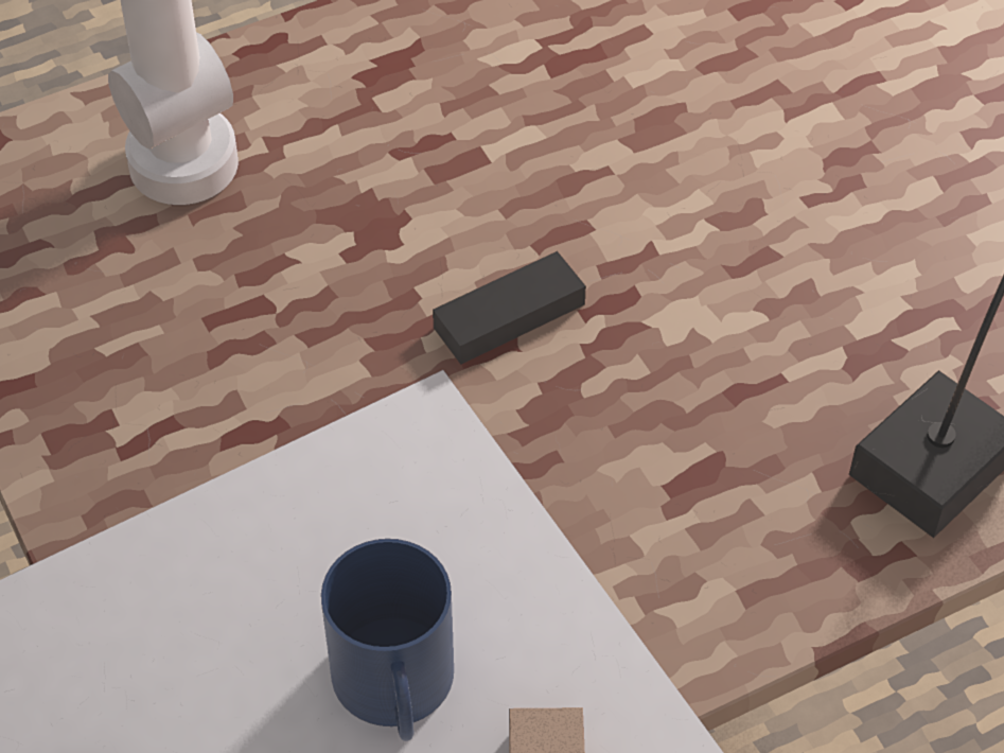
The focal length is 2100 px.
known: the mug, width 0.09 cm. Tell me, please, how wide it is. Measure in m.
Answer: Roughly 0.09 m. The 0.09 cm figure must have the wrong number or unit.
